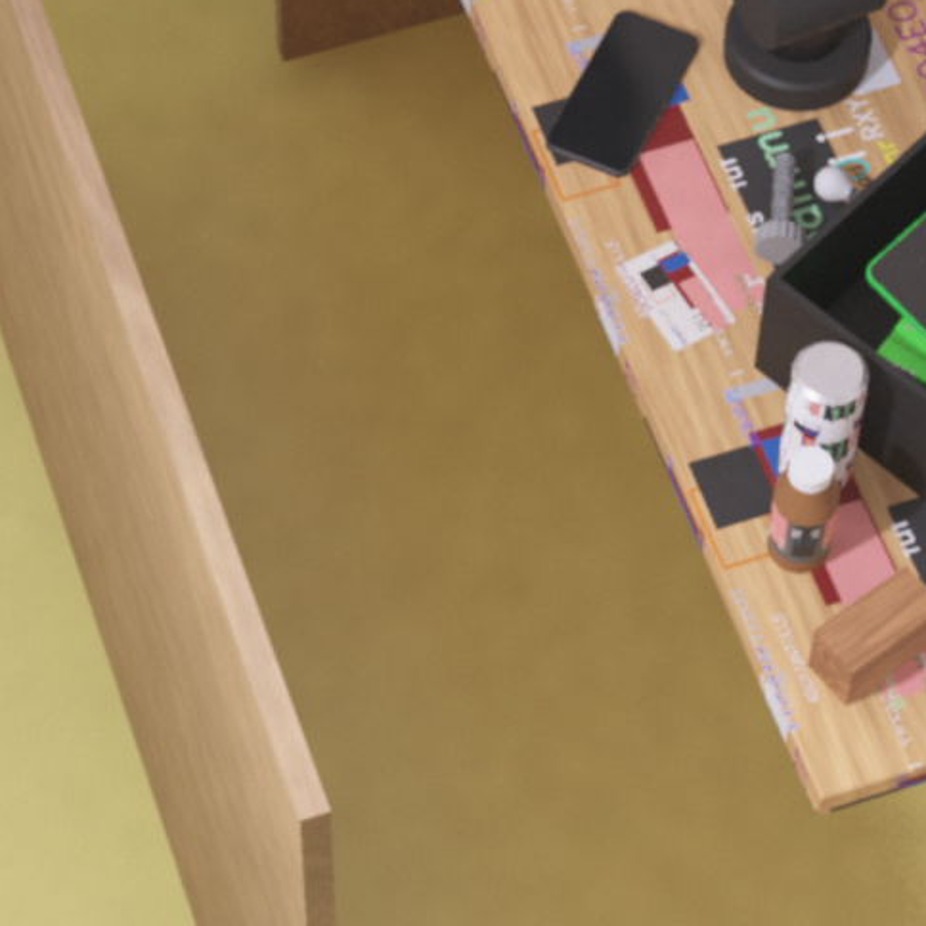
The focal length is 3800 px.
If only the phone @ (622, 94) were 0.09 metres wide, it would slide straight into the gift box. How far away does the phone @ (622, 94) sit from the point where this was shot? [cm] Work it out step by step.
True size ≈ 7.3 cm
Endpoints: (581, 71), (661, 115)
Size in pixels = √((661 − 581)² + (115 − 71)²) = 91 px
Distance from the camera = focal length × true size ÷ size in pixels = 3800 × 7.3 ÷ 91 = 304.8 cm
